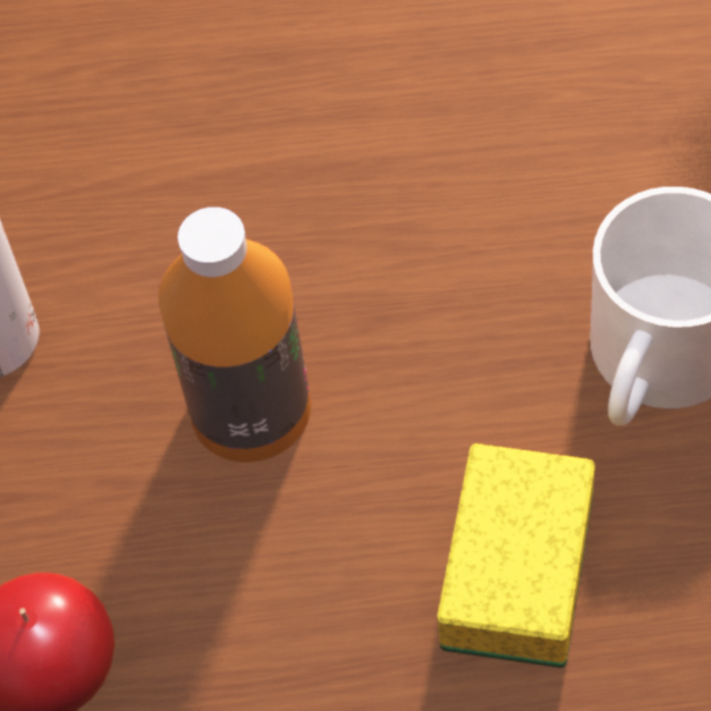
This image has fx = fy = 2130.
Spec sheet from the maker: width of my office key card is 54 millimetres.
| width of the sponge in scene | 63 millimetres |
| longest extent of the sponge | 103 millimetres |
